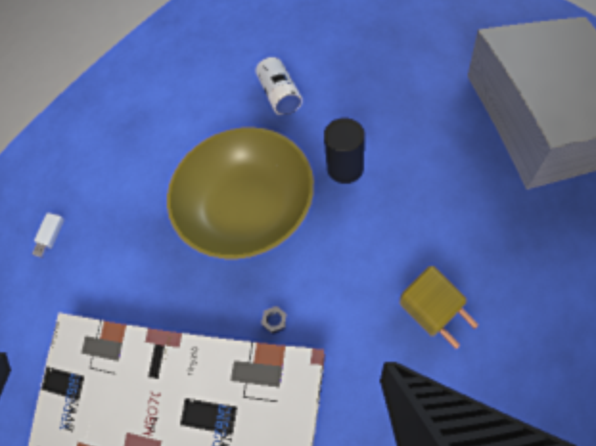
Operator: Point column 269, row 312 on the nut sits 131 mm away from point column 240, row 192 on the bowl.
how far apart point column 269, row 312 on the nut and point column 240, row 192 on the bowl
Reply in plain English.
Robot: The direct distance between point column 269, row 312 on the nut and point column 240, row 192 on the bowl works out to 131 mm.
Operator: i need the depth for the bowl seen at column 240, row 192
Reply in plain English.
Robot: The distance from the camera to the bowl seen at column 240, row 192 is 456 mm.
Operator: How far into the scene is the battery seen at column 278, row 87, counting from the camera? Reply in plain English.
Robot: The z-distance from the camera to the battery seen at column 278, row 87 is 476 mm.
